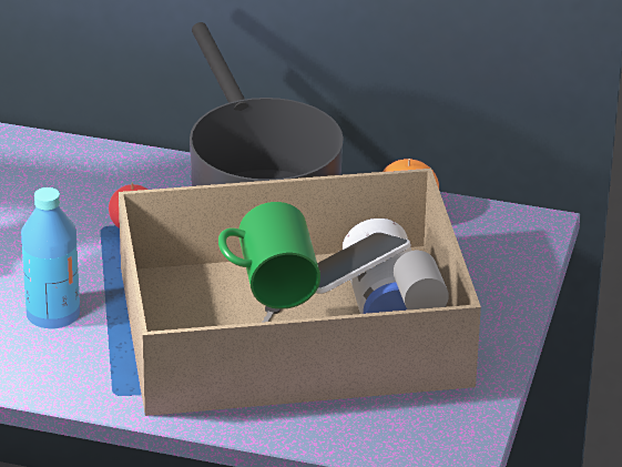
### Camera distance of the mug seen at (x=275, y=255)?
The camera depth at the mug seen at (x=275, y=255) is 2.96 m.

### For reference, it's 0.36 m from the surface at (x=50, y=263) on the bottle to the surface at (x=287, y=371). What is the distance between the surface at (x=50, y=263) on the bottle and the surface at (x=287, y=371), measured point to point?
The straight-line distance between the surface at (x=50, y=263) on the bottle and the surface at (x=287, y=371) is 0.36 m.

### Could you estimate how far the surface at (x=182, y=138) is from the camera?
In camera coordinates, the surface at (x=182, y=138) has a depth of 4.07 m.

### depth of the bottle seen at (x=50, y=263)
Measured from the camera, the bottle seen at (x=50, y=263) is 3.35 m away.

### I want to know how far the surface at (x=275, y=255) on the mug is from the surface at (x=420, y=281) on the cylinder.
From the surface at (x=275, y=255) on the mug to the surface at (x=420, y=281) on the cylinder it is 0.19 m.

